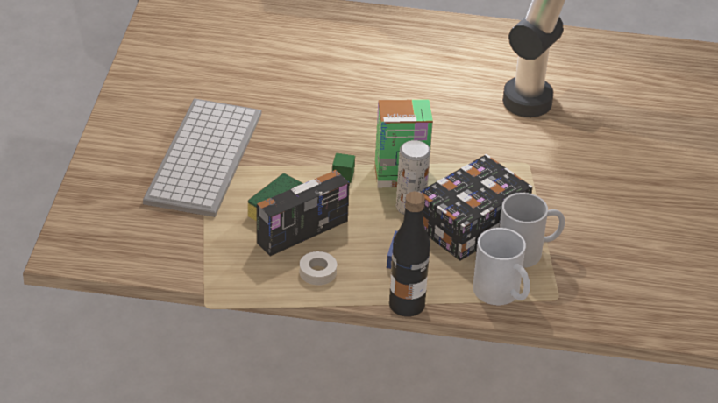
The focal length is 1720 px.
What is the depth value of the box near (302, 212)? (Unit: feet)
approximately 9.5 ft

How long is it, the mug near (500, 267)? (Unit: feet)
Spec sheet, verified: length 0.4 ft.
0.4 ft

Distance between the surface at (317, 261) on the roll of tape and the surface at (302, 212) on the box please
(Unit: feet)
approximately 0.3 ft

